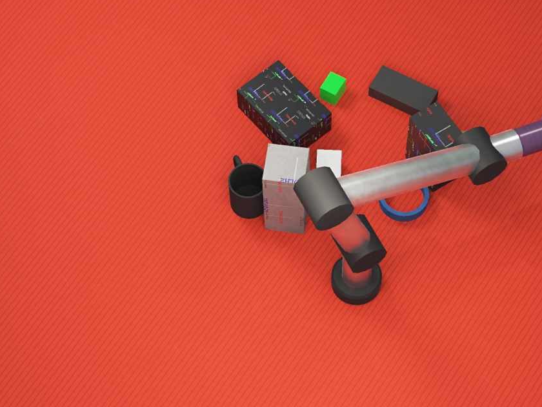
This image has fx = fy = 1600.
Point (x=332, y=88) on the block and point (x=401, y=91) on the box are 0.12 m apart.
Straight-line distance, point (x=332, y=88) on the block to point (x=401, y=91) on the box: 0.12 m.
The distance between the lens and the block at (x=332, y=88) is 2.77 m.
